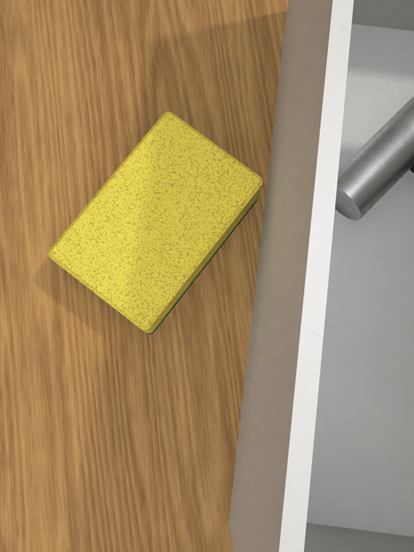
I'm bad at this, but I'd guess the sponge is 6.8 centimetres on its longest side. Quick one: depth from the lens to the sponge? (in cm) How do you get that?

True size ≈ 10.0 cm
Edges: (98, 295), (216, 145)
Apparent size = sqrt((216 - 98)^2 + (295 - 145)^2) = 191 px
Focal length ≈ 560 px
Distance = focal length * true size / apparent size = 560 * 10.0 / 191 = 29.3 cm
